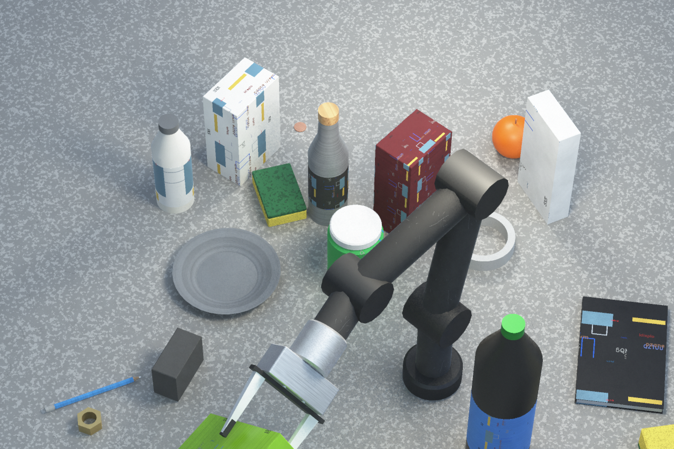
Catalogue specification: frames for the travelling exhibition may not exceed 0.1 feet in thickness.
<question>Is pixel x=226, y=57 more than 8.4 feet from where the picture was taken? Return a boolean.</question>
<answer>True</answer>
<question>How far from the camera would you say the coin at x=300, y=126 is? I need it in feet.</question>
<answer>10.3</answer>
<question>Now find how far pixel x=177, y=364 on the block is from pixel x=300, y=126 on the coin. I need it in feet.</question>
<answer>1.7</answer>
